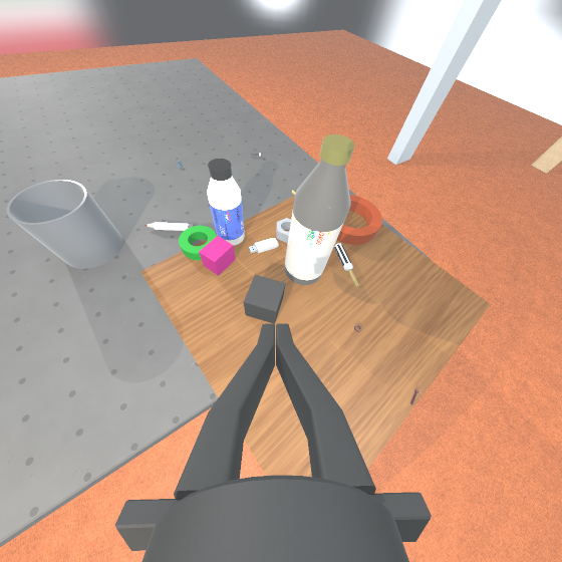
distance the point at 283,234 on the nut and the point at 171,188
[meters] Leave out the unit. 0.267
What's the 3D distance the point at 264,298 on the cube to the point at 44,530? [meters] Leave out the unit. 1.157
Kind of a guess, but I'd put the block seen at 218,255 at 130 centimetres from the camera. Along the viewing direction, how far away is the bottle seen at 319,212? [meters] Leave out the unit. 0.242
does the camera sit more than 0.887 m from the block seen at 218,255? no
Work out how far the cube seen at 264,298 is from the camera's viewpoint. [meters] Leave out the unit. 0.298
